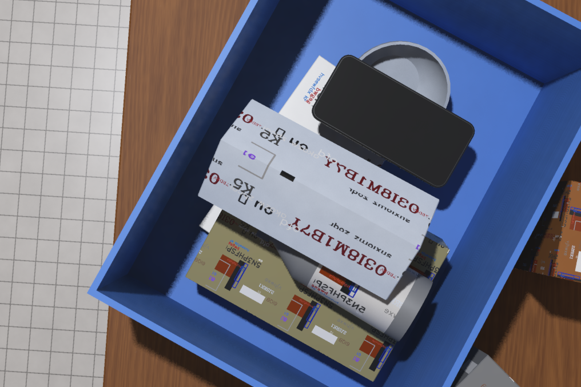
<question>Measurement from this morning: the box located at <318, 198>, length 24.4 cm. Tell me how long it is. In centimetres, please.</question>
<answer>Along its longest axis, the box located at <318, 198> measures 24.4 cm.</answer>
